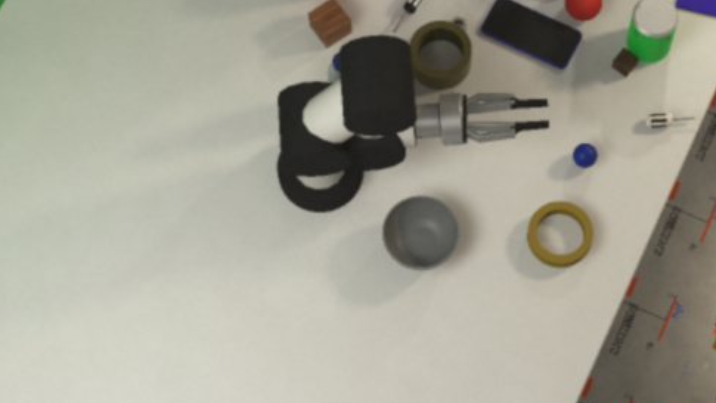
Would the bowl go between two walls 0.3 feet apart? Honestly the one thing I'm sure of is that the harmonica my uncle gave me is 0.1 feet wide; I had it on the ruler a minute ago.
no
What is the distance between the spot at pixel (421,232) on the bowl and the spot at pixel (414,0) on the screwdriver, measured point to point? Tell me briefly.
~1.3 feet
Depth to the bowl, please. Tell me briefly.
Close to 9.5 feet.
